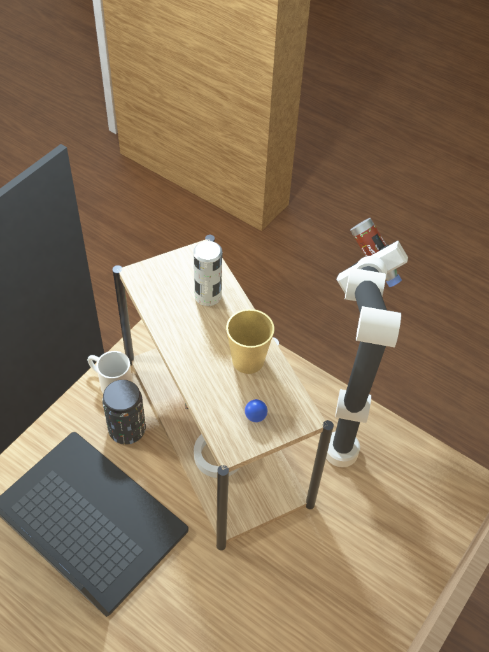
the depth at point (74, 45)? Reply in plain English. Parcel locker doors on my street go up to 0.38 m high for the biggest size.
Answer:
Somewhere near 3.65 m.
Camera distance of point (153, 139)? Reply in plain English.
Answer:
The camera is 3.03 m from point (153, 139).
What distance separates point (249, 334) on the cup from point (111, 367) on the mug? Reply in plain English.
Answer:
Straight line: 0.48 m.
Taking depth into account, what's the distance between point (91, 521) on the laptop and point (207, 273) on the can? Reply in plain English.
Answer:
They're about 0.56 m apart.
